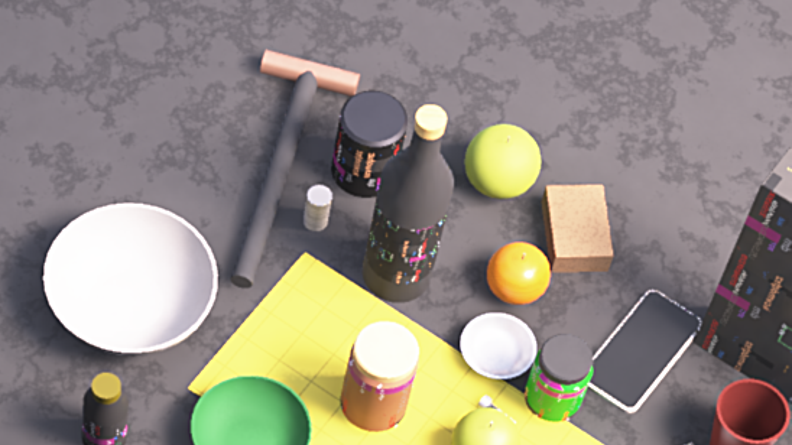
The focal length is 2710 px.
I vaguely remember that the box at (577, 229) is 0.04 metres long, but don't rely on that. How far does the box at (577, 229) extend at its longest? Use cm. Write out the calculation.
Distance: about 297.7 cm
Endpoints: (571, 185), (582, 271)
Size in pixels = sqrt((582 - 571)^2 + (271 - 185)^2) = 87 px
Physical size = distance * size in pixels / focal length = 297.7 * 87 / 2710 = 9.6 cm
